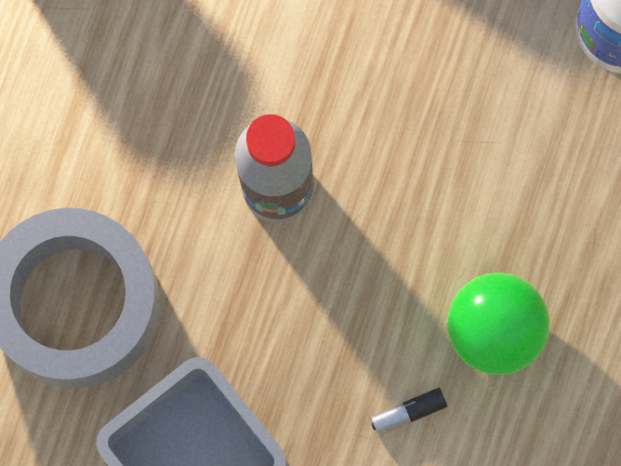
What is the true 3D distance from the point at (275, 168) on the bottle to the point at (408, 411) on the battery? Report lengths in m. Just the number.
0.2
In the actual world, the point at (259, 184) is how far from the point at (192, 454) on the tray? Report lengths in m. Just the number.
0.2
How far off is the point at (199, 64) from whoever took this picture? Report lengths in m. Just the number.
1.58
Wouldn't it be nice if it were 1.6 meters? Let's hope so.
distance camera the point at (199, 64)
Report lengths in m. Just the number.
1.58
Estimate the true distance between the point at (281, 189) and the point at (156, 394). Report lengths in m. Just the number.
0.16
